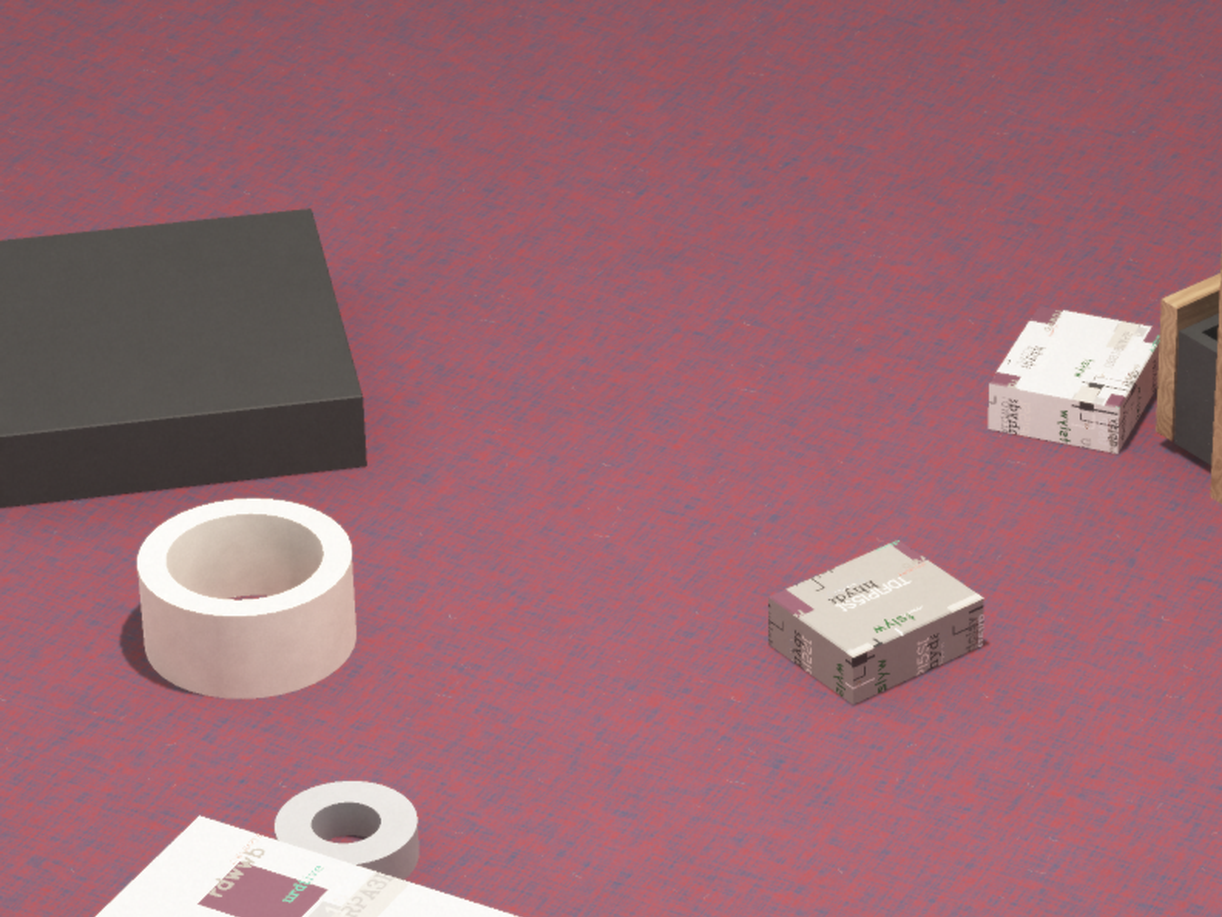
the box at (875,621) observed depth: 2.5 m.
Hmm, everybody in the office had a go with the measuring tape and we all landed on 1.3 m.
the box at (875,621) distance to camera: 1.3 m.
